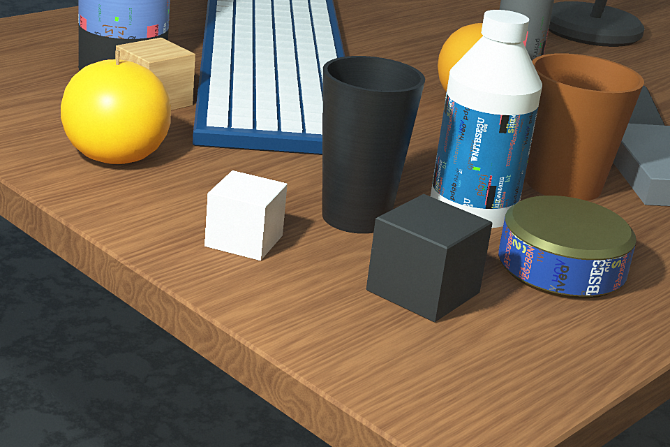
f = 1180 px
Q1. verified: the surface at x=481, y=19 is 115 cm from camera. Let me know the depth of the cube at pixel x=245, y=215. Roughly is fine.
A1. Around 66 cm.

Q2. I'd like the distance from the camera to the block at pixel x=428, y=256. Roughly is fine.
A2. Around 62 cm.

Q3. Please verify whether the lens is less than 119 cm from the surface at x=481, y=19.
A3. Yep.

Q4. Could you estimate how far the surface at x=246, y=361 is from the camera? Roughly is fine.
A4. Around 60 cm.

